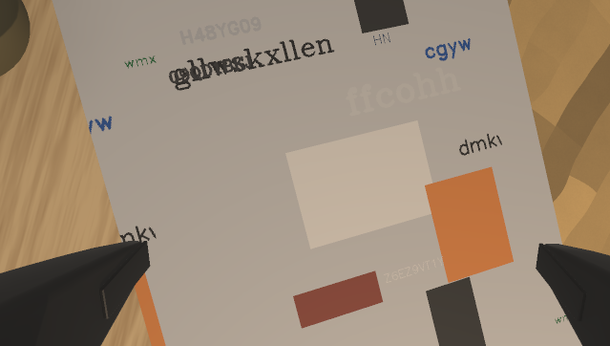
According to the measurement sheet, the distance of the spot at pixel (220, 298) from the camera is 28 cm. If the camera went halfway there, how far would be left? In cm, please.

14 cm

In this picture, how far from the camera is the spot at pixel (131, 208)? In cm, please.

~27 cm

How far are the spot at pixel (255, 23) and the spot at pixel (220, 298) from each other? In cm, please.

~15 cm

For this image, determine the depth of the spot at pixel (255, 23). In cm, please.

~29 cm

